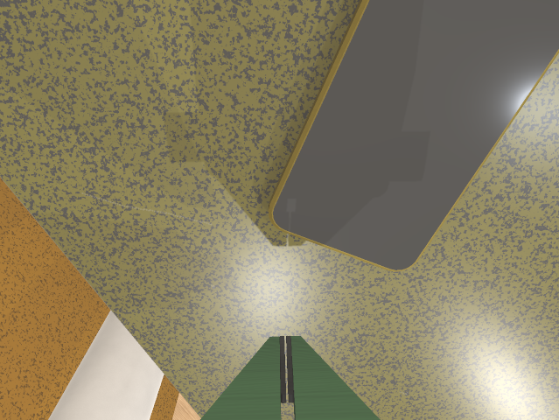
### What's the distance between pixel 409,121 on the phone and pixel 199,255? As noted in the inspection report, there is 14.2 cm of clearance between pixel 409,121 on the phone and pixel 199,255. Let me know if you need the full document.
The distance from pixel 409,121 on the phone to pixel 199,255 is 14.2 cm.

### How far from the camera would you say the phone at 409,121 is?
In camera coordinates, the phone at 409,121 has a depth of 19.8 cm.

